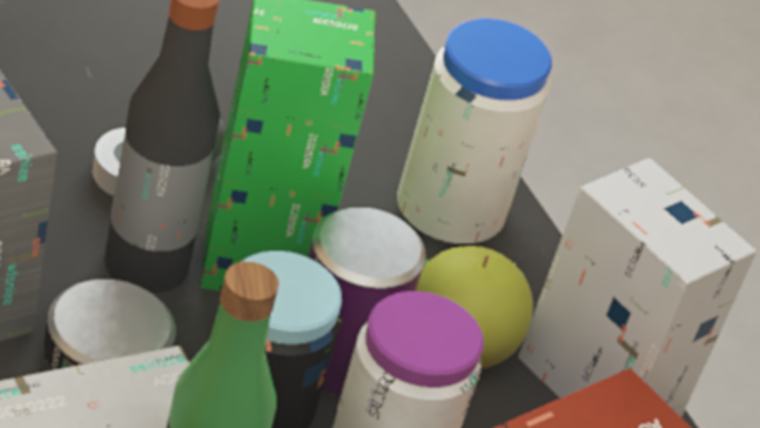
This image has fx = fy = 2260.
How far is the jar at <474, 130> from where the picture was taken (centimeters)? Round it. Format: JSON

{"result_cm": 155}

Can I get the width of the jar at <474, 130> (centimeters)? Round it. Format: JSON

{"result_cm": 8}

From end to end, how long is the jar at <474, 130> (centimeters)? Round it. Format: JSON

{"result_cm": 16}

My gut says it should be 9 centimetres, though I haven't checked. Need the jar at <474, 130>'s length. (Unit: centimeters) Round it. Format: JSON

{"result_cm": 16}

